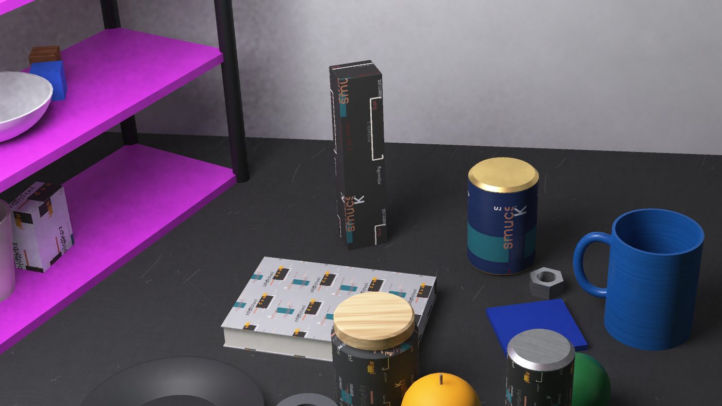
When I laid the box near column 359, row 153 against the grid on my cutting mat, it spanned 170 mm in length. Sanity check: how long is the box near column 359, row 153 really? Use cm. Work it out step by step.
True span = 17.0 cm (given)
Answer: 17.0 cm
